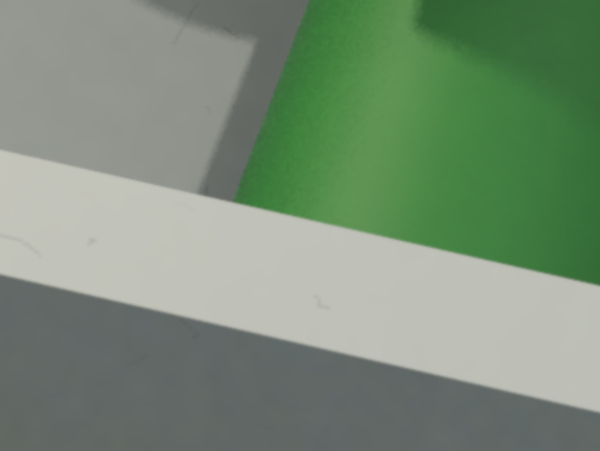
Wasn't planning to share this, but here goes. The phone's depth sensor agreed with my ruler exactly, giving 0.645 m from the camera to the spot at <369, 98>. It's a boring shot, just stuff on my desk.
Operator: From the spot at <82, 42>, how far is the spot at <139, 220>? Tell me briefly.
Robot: Straight line: 0.236 m.
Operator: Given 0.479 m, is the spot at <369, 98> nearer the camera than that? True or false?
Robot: False
